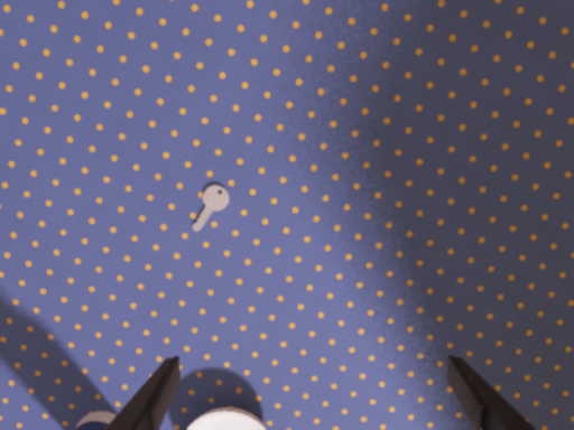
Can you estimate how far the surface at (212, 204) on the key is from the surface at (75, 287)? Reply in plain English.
It's about 14.7 cm.

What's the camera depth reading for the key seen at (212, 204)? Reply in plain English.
42.3 cm.

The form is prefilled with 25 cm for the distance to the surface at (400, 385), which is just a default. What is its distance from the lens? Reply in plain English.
Depth: 45.8 cm.

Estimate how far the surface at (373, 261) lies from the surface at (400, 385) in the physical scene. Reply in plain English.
Straight line: 12.3 cm.

